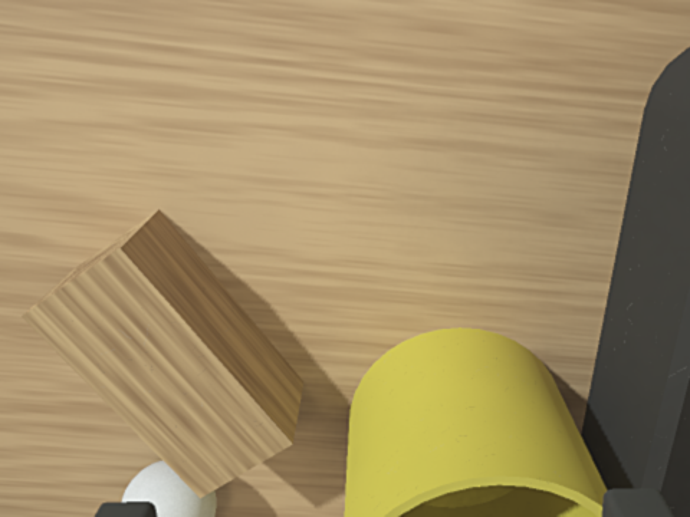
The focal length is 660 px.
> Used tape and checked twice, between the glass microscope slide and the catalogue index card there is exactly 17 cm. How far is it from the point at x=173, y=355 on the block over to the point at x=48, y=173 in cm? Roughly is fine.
8 cm.
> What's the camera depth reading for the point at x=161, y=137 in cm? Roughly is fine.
24 cm.
